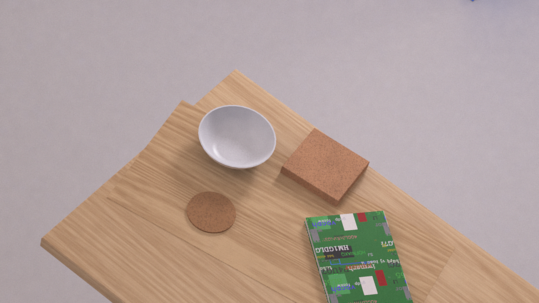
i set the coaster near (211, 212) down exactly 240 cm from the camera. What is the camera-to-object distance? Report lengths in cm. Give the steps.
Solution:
Distance ≈ 240.0 cm, as given
So the depth is 240.0 cm.
